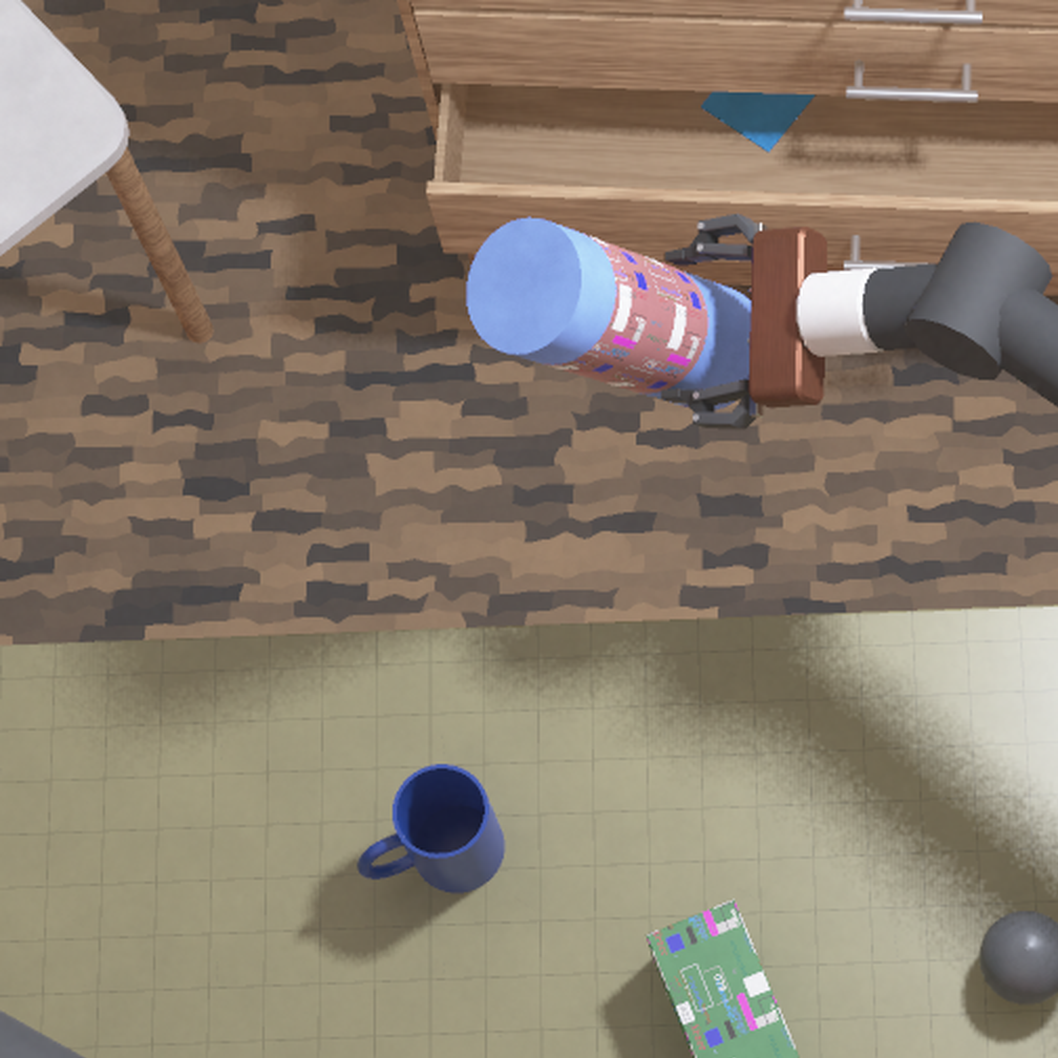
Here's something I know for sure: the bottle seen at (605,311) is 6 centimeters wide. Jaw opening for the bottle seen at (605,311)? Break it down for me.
True span = 6.0 cm (as stated)
So the width is 6.0 cm.
